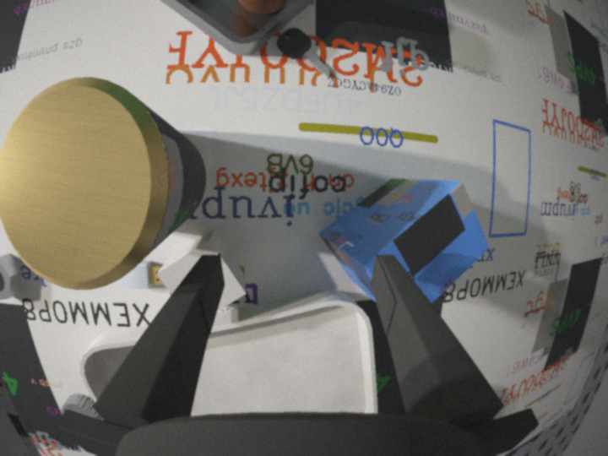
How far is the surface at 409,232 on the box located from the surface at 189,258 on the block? 11.7 cm
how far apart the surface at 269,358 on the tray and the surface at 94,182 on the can 19 cm
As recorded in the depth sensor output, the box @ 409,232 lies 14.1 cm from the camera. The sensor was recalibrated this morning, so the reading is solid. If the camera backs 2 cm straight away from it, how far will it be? 16.1 cm
